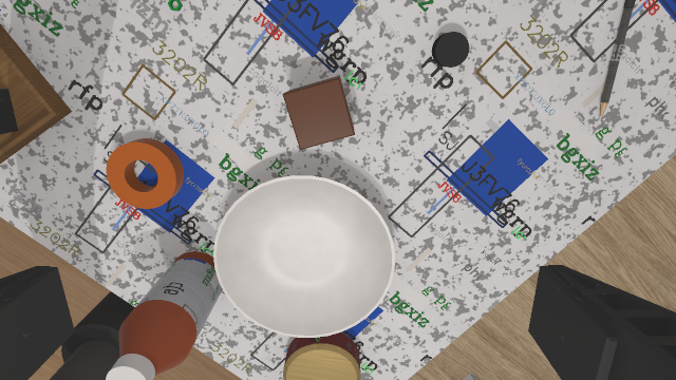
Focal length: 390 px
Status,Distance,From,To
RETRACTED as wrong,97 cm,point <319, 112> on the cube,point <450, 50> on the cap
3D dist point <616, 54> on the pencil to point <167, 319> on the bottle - 45 cm.
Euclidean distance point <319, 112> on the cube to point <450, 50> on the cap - 13 cm.
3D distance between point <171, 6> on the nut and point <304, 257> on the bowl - 27 cm.
